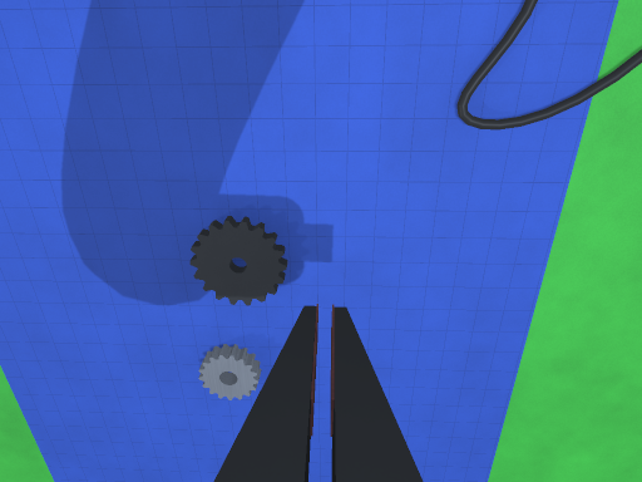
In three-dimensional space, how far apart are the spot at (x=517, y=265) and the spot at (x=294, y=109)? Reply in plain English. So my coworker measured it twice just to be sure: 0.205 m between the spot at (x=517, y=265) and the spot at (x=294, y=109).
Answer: The 3D distance between the spot at (x=517, y=265) and the spot at (x=294, y=109) comes to 0.205 m.
